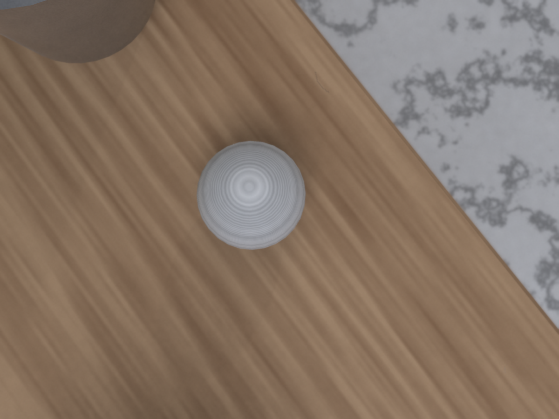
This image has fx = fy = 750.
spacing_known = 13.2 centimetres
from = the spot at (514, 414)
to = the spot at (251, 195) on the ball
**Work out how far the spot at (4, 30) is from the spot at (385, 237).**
15.6 centimetres

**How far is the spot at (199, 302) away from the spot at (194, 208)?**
3.7 centimetres

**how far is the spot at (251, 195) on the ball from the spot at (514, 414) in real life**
13.2 centimetres

